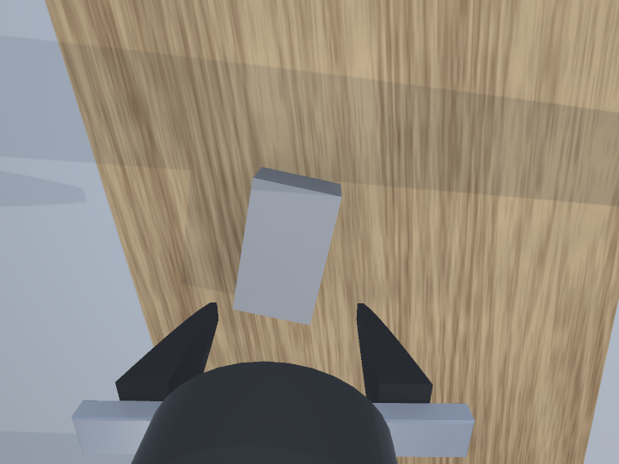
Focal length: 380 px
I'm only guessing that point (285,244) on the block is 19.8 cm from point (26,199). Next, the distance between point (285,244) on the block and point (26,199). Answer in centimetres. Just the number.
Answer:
18
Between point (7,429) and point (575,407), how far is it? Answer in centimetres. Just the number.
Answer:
47.5
